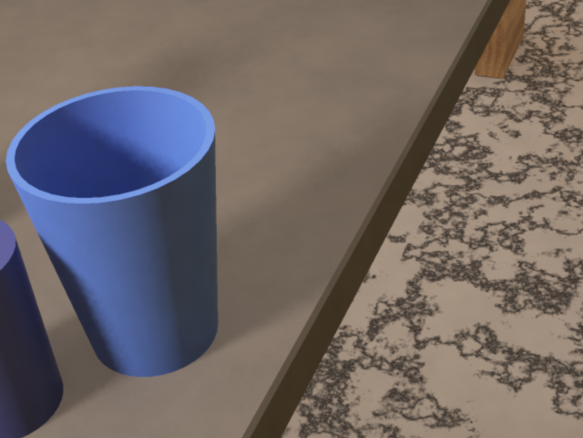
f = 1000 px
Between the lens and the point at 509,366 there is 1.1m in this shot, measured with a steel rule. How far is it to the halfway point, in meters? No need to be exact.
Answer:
0.55m
